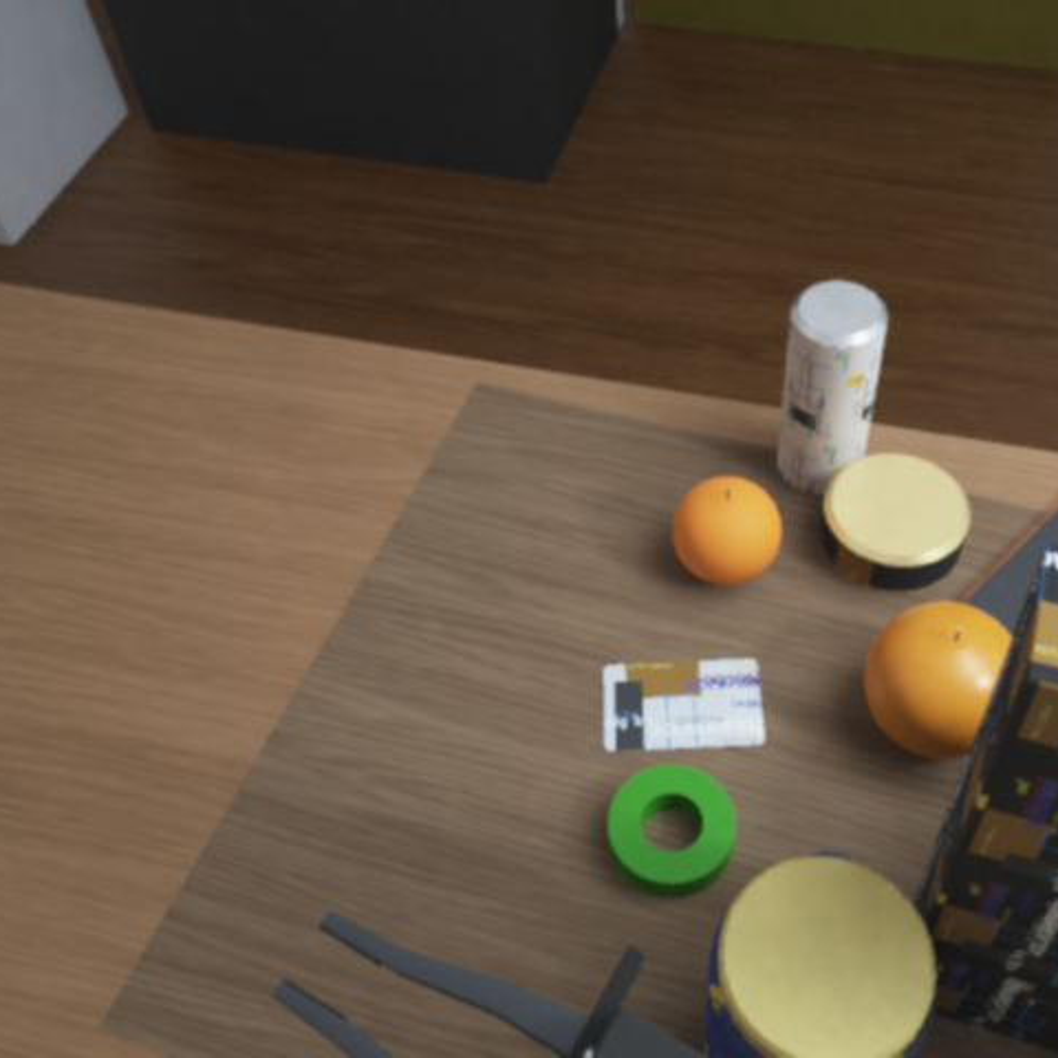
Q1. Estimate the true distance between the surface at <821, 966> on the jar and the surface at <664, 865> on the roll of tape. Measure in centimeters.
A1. 15.5

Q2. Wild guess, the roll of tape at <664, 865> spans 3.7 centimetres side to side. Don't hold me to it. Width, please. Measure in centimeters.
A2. 6.3

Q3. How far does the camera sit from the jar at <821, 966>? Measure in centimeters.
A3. 46.9

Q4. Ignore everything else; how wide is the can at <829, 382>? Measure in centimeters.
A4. 5

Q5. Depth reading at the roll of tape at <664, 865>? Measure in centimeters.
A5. 61.3

